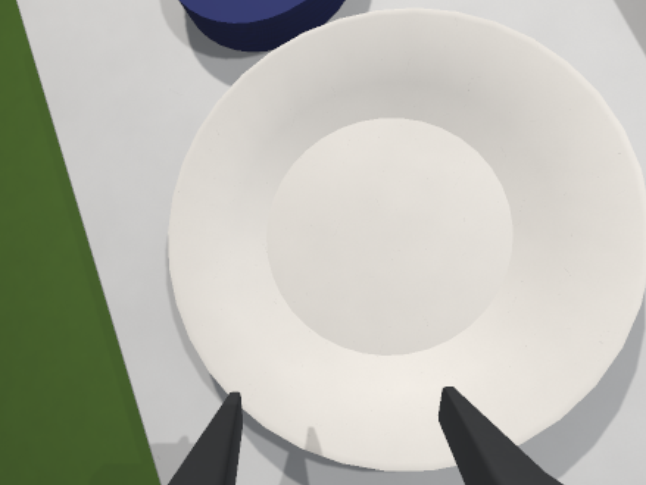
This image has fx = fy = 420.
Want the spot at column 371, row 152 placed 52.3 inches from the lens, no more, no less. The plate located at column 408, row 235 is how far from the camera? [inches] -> 7.9 inches
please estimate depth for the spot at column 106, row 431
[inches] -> 42.4 inches
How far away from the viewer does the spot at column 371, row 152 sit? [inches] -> 8.3 inches
